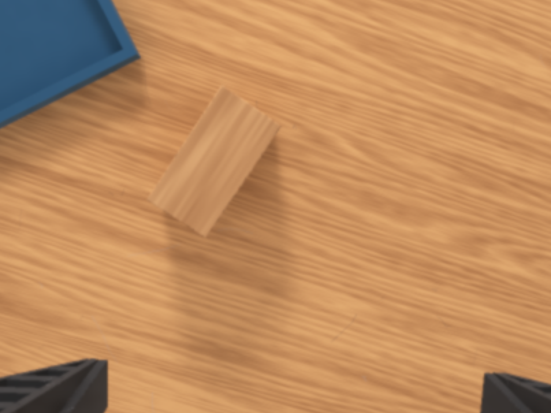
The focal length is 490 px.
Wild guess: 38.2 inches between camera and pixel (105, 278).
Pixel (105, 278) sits 12.5 inches from the camera.
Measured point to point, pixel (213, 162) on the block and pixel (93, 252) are 4.5 inches apart.
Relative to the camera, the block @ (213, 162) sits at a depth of 10.3 inches.
